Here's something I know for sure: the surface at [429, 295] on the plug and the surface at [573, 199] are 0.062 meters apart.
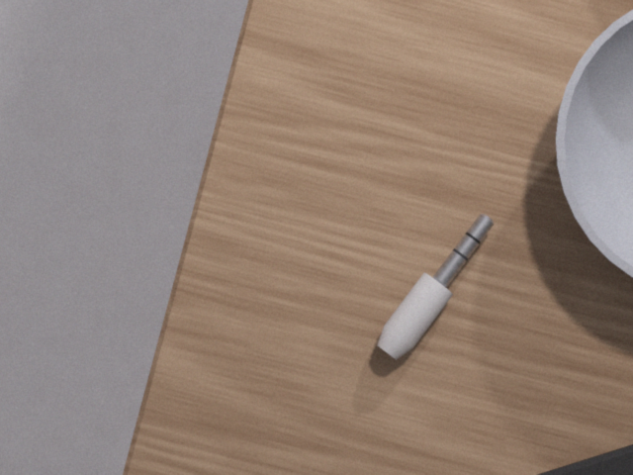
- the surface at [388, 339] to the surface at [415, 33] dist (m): 0.113
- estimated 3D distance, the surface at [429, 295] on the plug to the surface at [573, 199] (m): 0.062
